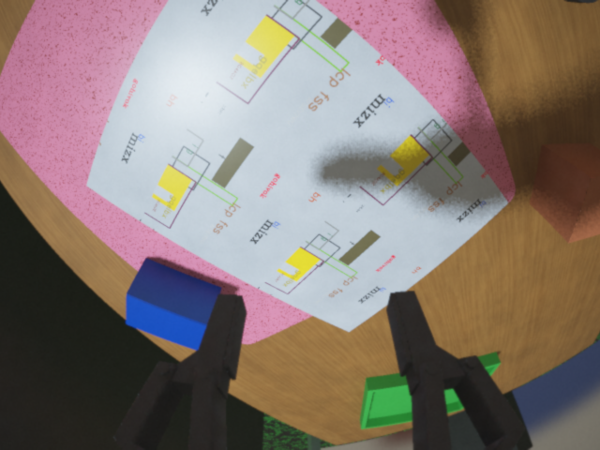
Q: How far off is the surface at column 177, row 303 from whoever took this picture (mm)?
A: 231 mm.
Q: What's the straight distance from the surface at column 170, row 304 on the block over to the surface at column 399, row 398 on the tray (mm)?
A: 415 mm.
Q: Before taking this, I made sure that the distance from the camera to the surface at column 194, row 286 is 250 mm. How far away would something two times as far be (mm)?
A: 500 mm.
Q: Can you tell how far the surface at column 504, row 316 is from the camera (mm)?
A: 307 mm.
